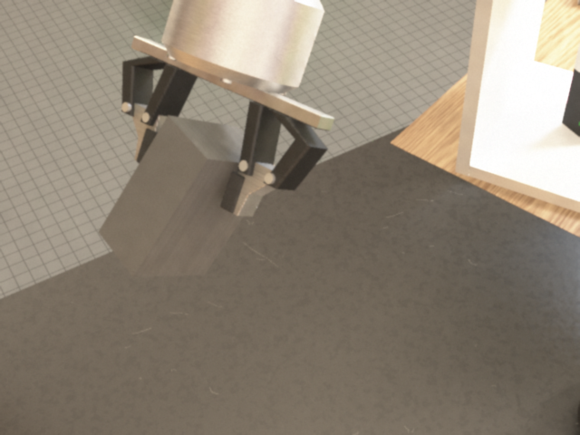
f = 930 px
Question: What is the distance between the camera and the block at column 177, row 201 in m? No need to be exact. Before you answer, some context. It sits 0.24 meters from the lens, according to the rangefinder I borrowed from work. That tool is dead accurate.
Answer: I'll go with the given 0.24 meters.

